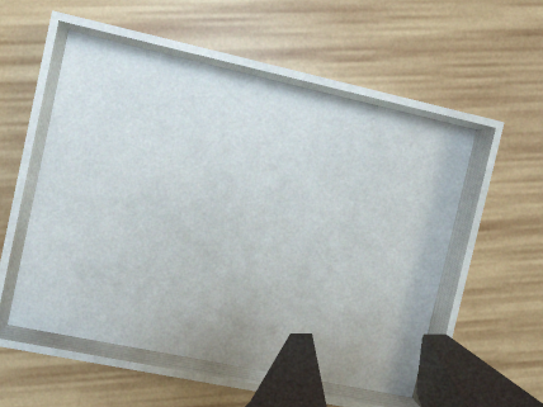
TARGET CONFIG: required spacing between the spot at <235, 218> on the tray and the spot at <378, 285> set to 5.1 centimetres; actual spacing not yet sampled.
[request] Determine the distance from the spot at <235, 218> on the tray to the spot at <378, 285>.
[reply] Measured in 3D, the distance from the spot at <235, 218> on the tray to the spot at <378, 285> is 7 centimetres.
